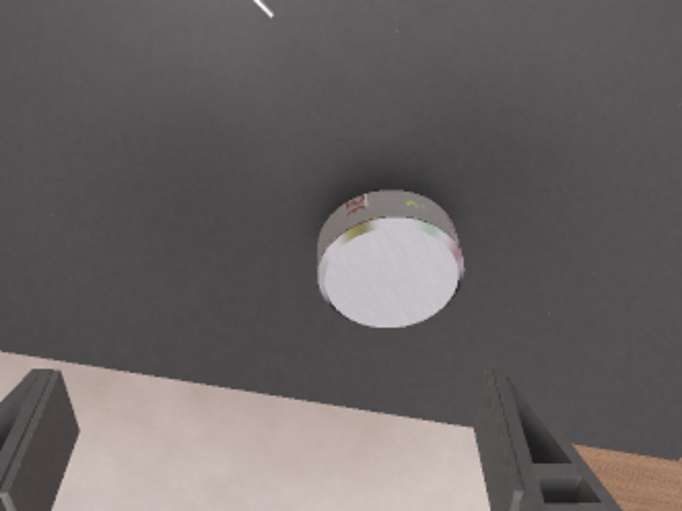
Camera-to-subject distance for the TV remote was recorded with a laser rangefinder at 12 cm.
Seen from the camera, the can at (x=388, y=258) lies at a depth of 38.4 cm.
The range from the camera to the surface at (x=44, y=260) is 42.3 cm.
